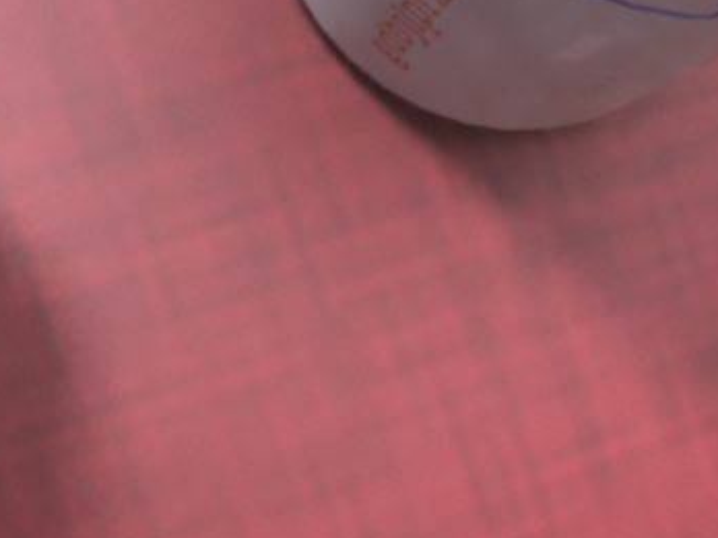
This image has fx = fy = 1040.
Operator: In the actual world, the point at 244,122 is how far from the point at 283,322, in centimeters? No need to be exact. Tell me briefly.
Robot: I get 3 centimetres.
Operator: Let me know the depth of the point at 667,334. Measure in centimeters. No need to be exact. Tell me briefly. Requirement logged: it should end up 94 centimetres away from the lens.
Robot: It's about 15 centimetres away.
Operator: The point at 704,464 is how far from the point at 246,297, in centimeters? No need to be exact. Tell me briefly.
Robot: It comes to 7 centimetres.
